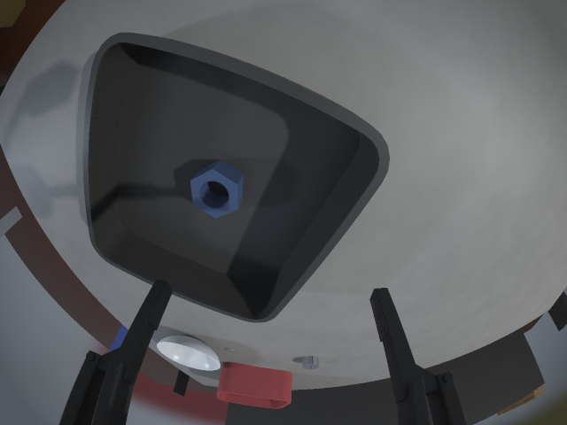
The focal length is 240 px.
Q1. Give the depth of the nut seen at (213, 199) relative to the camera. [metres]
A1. The z-distance from the camera to the nut seen at (213, 199) is 0.194 m.

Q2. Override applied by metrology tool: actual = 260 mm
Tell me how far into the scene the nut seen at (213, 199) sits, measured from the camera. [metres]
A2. The camera is separated from the nut seen at (213, 199) by 0.26 m.

